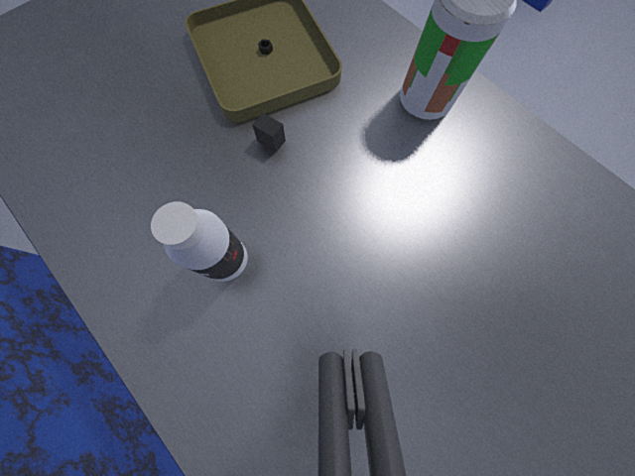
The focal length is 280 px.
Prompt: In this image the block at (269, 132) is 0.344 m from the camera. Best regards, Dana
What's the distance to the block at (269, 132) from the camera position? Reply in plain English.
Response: Depth: 0.344 m.

